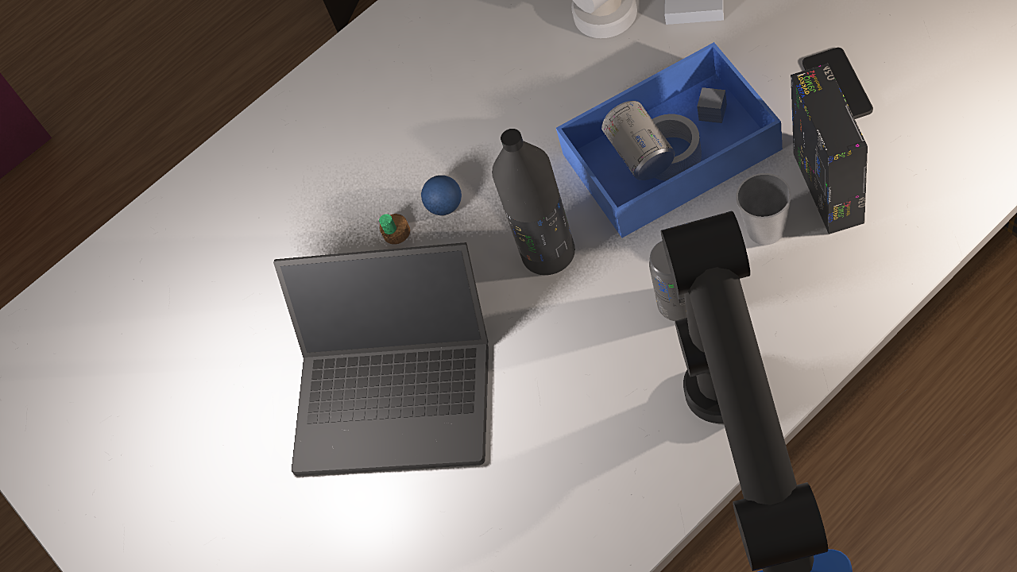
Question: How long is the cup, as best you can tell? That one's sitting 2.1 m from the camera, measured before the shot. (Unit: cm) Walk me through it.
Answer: Depth = 210.0 cm, as given
Endpoints: (763, 173), (763, 244)
Apparent size = 244 - 173 = 71 px
Focal length ≈ 1390 px
True size = depth × apparent size / focal length = 210.0 × 71 / 1390 = 10.7 cm
